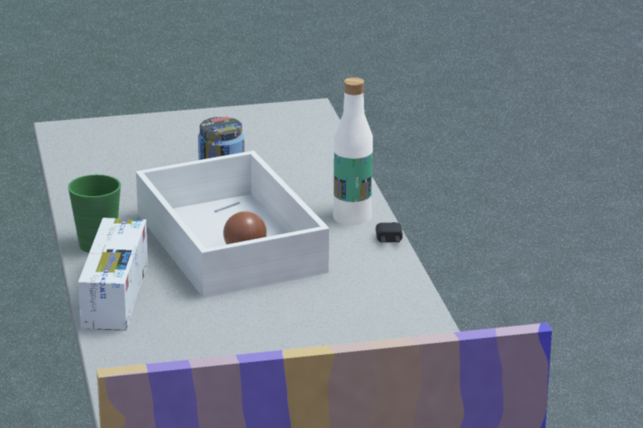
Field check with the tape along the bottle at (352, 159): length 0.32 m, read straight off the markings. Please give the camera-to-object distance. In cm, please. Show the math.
Actual size = 32.0 cm (as stated)
Edge pixels: (352, 224), (354, 77)
Apparent size = sqrt((354 - 352)**2 + (224 - 77)**2) = 147 px
Focal length ~ 1930 px
Depth = focal length * actual size / apparent size = 1930 * 32.0 / 147 = 420.1 cm
